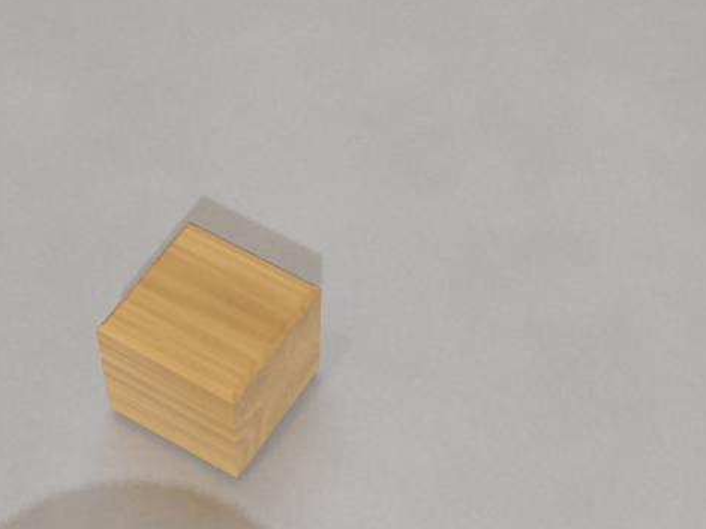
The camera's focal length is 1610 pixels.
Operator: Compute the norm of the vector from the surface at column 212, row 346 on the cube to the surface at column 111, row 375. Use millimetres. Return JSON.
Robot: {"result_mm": 20}
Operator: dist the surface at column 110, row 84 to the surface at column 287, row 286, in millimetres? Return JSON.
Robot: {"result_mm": 74}
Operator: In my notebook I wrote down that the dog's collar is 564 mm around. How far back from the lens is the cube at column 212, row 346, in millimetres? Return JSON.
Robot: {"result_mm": 231}
